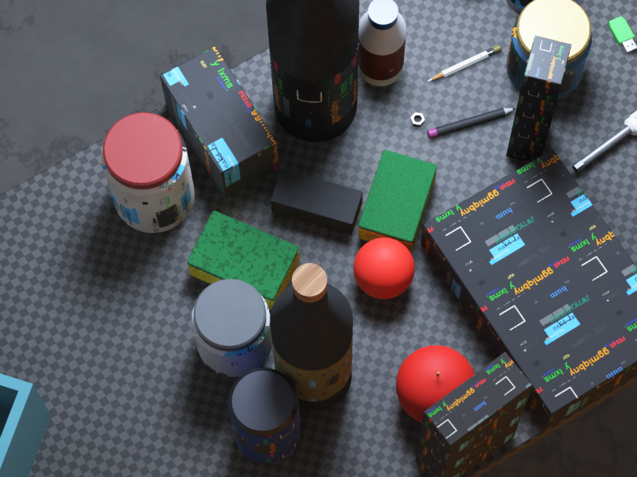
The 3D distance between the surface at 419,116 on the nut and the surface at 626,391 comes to 2.4 feet.
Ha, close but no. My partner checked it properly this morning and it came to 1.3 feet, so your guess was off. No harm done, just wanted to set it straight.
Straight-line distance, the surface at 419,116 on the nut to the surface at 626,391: 1.3 feet.
